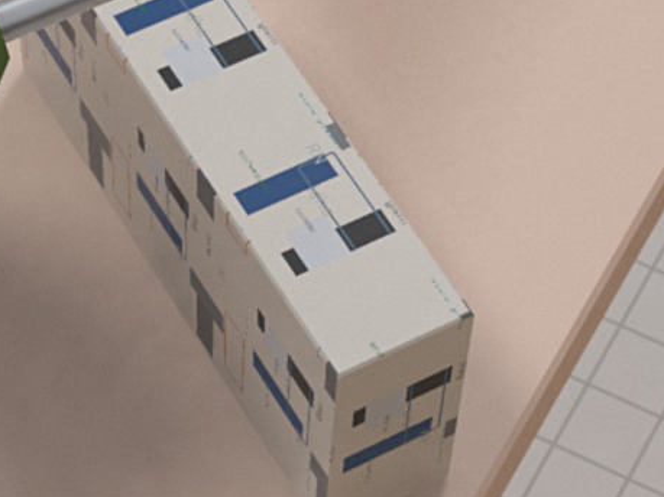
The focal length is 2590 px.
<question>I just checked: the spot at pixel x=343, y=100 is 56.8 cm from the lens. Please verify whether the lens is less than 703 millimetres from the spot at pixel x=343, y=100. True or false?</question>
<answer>True</answer>
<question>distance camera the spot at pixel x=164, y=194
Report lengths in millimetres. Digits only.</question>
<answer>509</answer>
